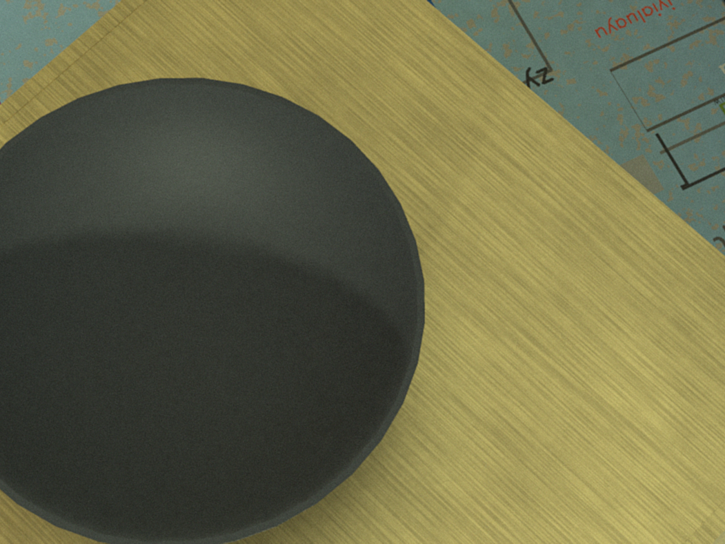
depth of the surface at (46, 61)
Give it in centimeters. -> About 114.9 cm
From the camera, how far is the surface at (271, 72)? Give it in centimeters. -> About 88.5 cm
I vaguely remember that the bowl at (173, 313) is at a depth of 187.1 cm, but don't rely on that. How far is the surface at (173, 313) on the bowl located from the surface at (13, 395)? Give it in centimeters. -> About 7.7 cm
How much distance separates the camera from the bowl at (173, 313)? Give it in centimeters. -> About 83.9 cm
